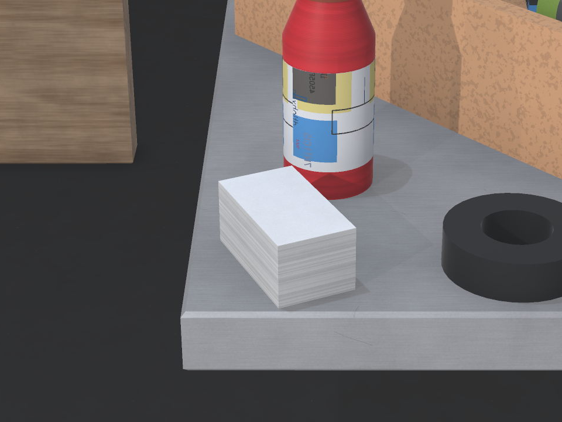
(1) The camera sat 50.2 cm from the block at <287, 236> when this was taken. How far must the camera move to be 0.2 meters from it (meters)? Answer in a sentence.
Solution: It works out to 0.302 meters.
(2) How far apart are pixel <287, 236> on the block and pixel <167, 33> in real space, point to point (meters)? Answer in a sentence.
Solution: The distance from pixel <287, 236> on the block to pixel <167, 33> is 2.111 meters.
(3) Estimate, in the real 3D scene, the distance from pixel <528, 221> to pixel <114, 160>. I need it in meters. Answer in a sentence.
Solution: As the crow flies, pixel <528, 221> to pixel <114, 160> is 1.622 meters.
